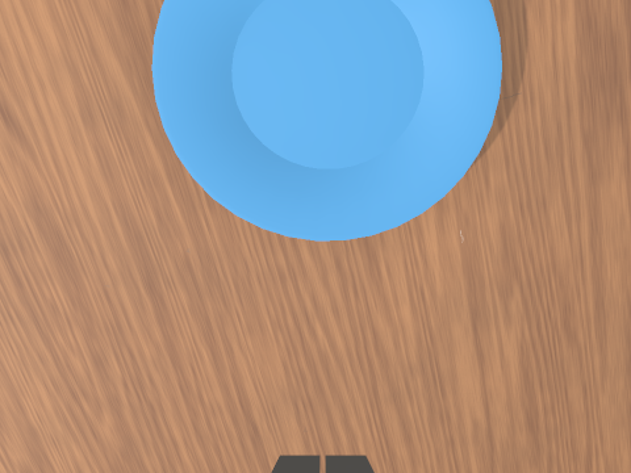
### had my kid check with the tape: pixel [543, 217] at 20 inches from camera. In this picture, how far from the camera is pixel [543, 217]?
20 inches.

